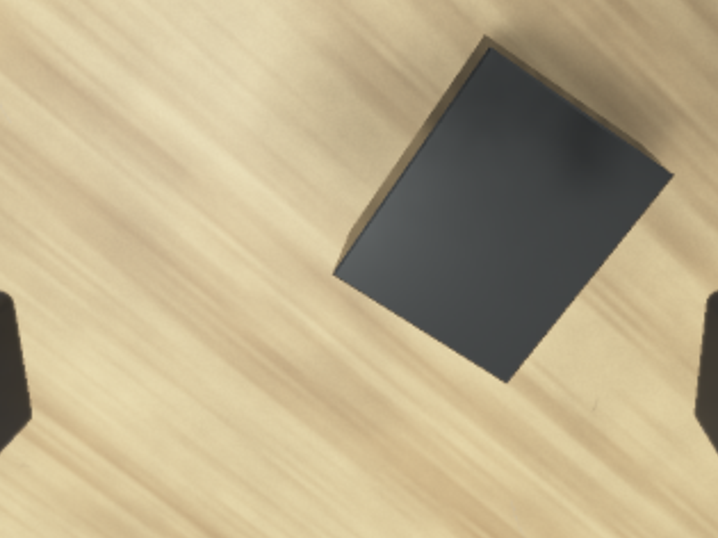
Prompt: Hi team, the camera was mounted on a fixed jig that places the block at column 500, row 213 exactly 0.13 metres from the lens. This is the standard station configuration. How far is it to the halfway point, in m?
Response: 0.065 metres.

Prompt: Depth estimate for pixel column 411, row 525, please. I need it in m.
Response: 0.189 metres.

